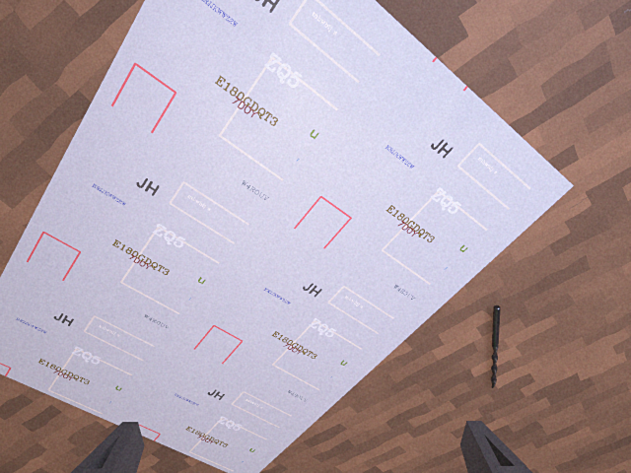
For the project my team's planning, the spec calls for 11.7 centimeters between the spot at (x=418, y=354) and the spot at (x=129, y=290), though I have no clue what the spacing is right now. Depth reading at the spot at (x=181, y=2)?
17.5 centimeters
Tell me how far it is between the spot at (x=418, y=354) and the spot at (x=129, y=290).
17.7 centimeters
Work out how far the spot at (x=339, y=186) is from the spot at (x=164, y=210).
9 centimeters
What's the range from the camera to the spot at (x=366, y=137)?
20.3 centimeters
